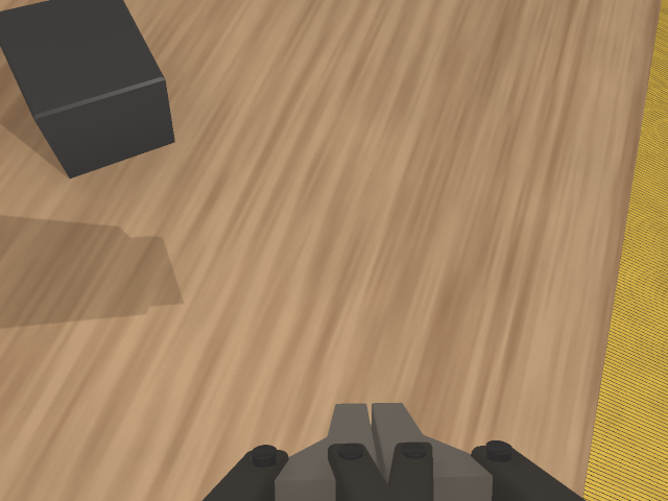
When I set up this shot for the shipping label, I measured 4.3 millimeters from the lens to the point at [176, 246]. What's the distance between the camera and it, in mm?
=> It looks closer to 210 millimeters, so I'd double-check that 4.3 millimeters.
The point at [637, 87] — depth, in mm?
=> 300 millimeters
